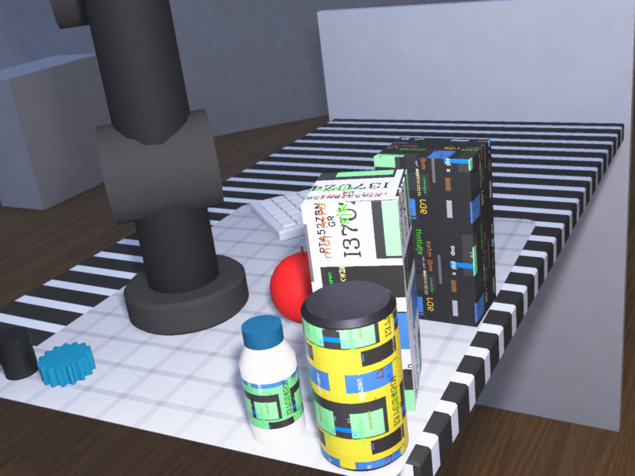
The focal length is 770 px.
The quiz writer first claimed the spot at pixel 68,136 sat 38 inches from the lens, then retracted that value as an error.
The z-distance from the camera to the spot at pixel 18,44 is 143 inches.
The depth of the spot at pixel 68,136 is 130 inches.
